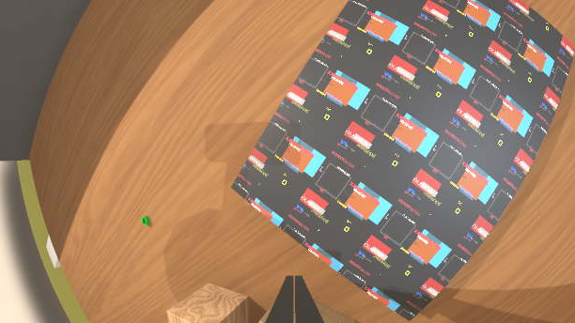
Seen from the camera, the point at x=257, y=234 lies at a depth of 20.6cm.
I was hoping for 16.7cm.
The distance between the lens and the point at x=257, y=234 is 20.6cm.
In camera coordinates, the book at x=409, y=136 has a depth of 14.6cm.
